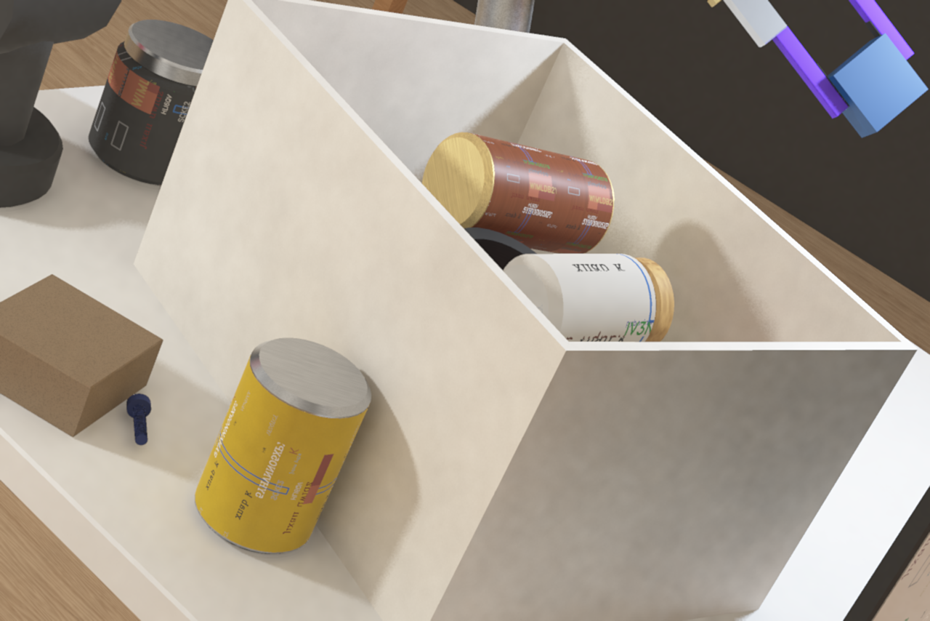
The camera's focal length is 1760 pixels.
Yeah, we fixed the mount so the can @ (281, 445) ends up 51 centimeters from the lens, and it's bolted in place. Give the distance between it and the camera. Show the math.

Distance from the camera ≈ 51.0 cm (from the question)
No estimate is needed, so the answer is 51.0 cm.
